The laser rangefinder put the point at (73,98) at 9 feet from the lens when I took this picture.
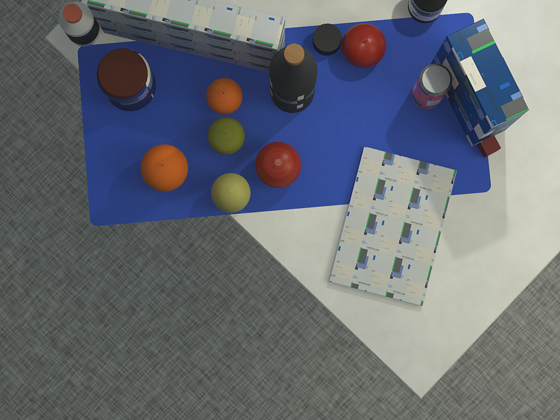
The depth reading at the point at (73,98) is 9 feet.
